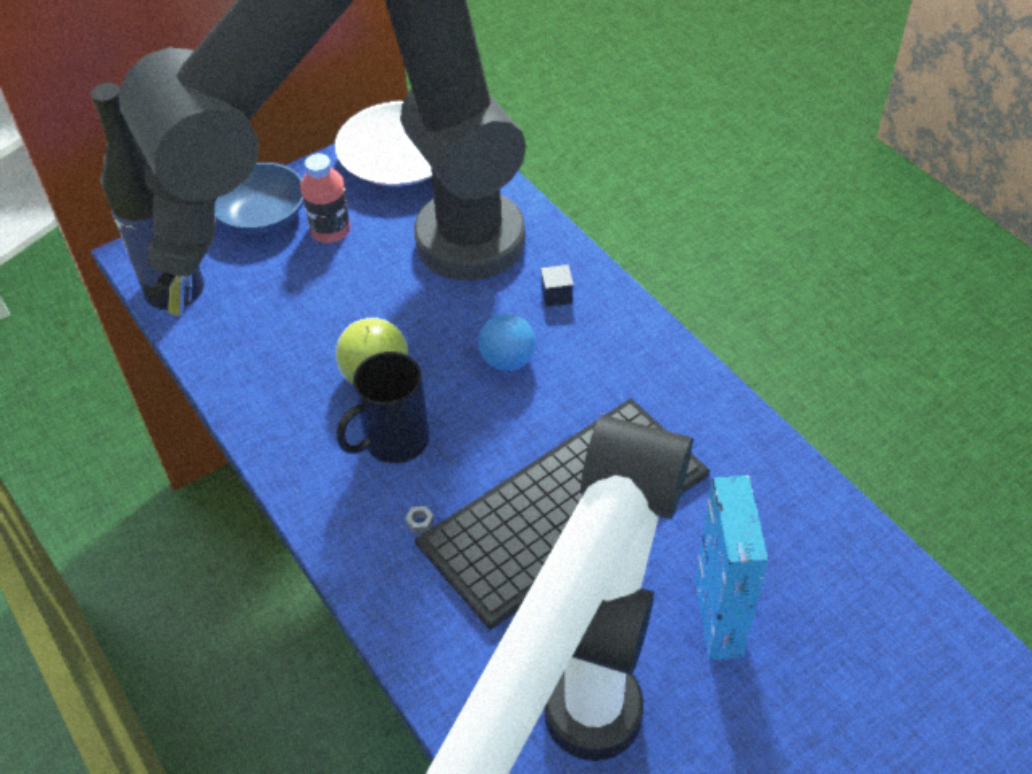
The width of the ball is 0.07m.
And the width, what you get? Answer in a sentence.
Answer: For the ball, the width is 0.07m.
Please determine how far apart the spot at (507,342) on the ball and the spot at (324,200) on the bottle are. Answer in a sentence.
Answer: The spot at (507,342) on the ball and the spot at (324,200) on the bottle are 0.36m apart.
